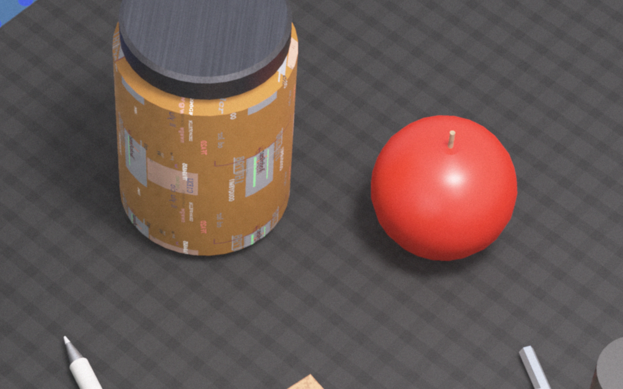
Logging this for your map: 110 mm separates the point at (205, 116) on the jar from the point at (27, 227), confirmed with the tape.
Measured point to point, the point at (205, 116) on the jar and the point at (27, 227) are 110 mm apart.
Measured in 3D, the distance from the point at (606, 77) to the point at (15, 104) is 237 mm.
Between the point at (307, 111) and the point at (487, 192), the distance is 103 mm.
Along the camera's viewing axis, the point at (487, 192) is 728 mm out.
